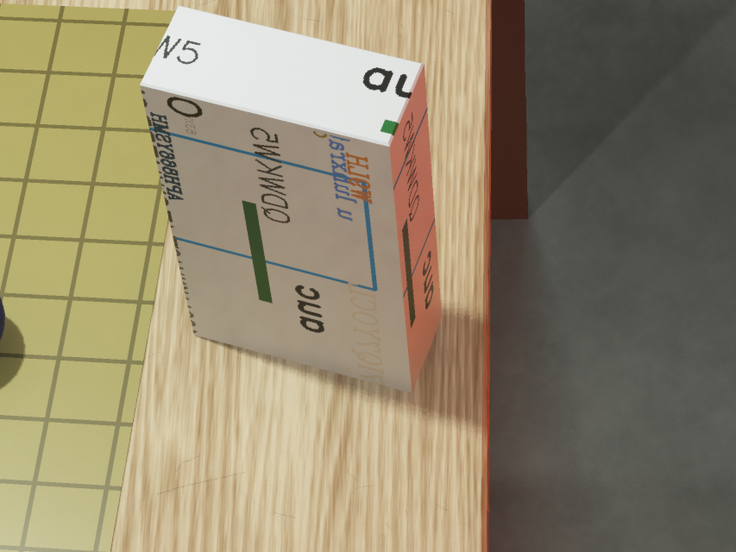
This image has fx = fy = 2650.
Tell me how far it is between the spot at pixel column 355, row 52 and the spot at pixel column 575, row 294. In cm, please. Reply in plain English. That's roughly 91.6 centimeters.
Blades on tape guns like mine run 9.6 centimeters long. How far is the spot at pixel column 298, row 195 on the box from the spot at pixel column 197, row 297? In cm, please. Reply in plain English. About 10.1 centimeters, straight-line.
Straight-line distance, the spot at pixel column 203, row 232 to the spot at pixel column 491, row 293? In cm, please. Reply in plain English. About 85.2 centimeters.
